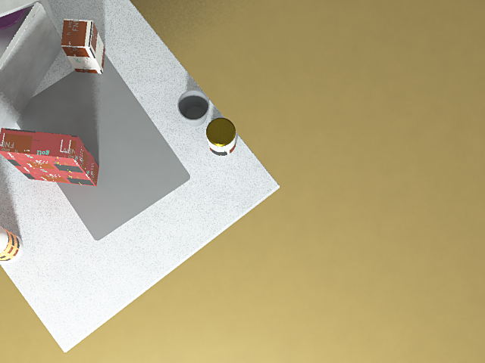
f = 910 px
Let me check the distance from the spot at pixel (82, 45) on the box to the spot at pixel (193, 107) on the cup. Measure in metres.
About 0.34 metres, straight-line.
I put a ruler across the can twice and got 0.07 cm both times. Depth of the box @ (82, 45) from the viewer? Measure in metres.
I'd estimate 2.21 metres.
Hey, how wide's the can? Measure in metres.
Roughly 0.07 metres. The 0.07 cm figure must have the wrong number or unit.
